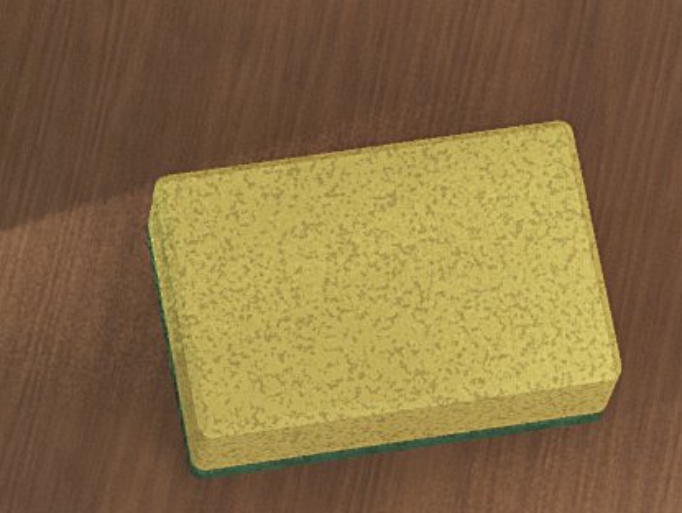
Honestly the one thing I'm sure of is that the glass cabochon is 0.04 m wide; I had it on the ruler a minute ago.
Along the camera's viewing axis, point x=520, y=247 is 1.21 m out.
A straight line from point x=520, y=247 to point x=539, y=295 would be 0.01 m long.
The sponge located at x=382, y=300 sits 1.21 m from the camera.
